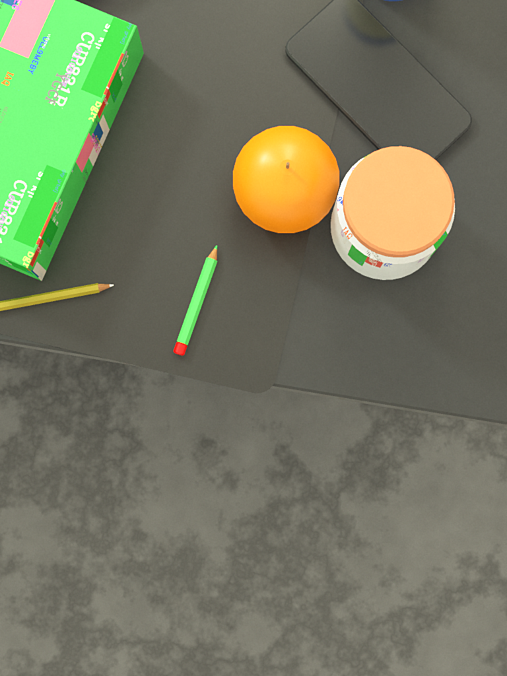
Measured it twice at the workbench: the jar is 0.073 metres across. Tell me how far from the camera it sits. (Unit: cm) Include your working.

Real size ≈ 7.3 cm (as stated)
Edges: (338, 195), (448, 231)
Size in the image = sqrt((448 - 338)^2 + (231 - 195)^2) = 116 px
Focal length ≈ 1190 px
Depth = focal length * real size / size in the image = 1190 * 7.3 / 116 = 74.9 cm
